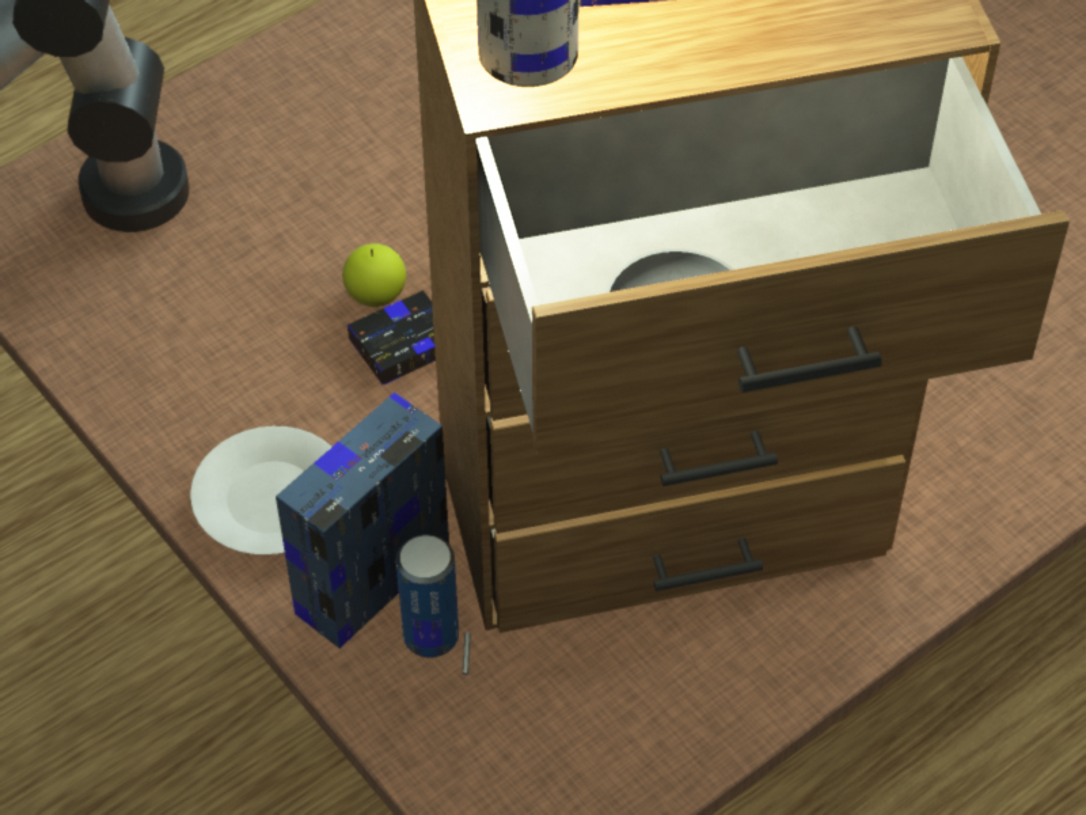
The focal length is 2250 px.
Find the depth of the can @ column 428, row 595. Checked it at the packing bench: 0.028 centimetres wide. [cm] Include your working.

0.028 centimetres can't be right, so I'll go by the picture.
True size ≈ 5.2 cm
Edges: (399, 597), (456, 594)
Size in the image = sqrt((456 - 399)^2 + (597 - 594)^2) = 57 px
Depth = focal length * true size / size in the image = 2250 * 5.2 / 57 = 205.3 cm
